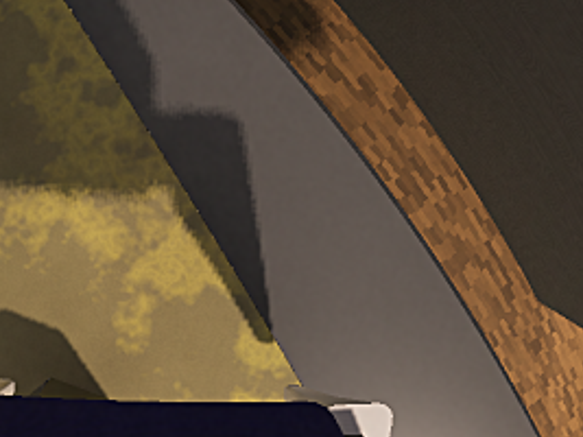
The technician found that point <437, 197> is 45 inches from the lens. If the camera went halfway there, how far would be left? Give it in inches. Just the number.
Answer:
22.5
